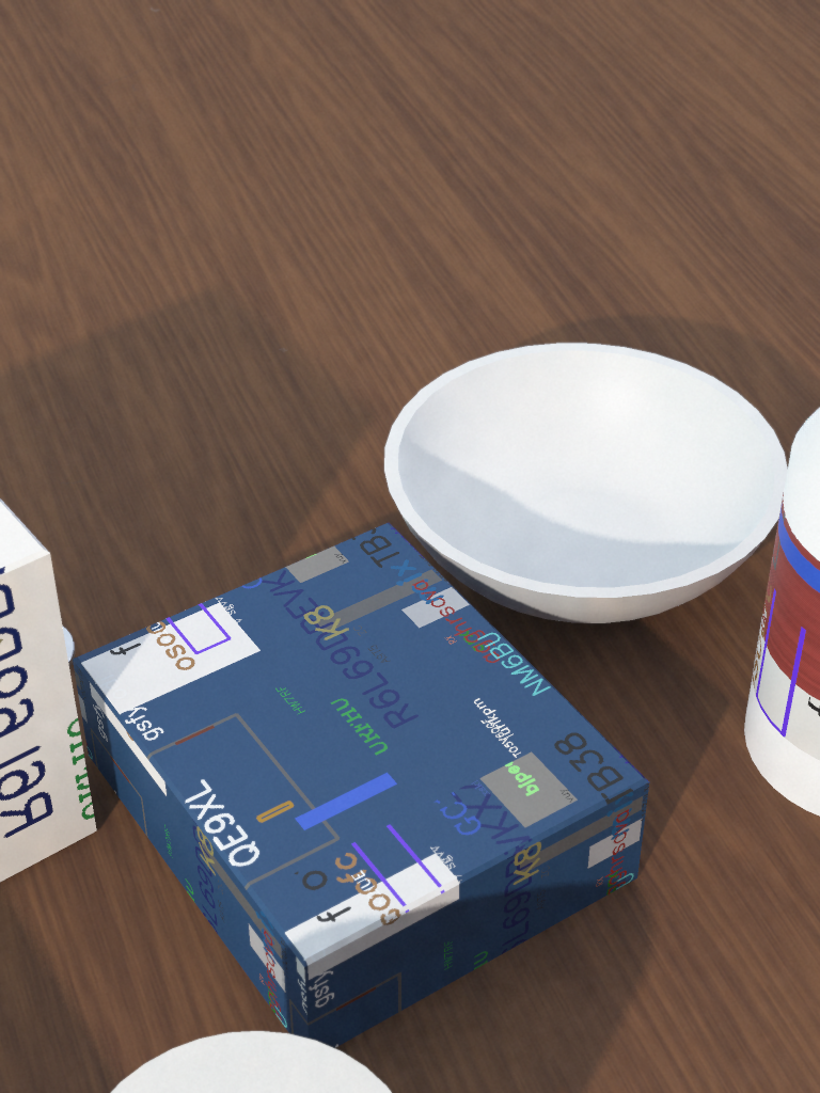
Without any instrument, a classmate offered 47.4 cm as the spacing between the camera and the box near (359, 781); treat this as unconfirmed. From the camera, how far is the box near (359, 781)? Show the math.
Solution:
True span ≈ 7.8 cm
Edges: (172, 871), (534, 668)
Span in the image = √((534 − 172)² + (871 − 668)²) = 415 px
Focal length ≈ 1900 px
Depth = focal length × true span ÷ span in the image = 1900 × 7.8 ÷ 415 = 35.7 cm
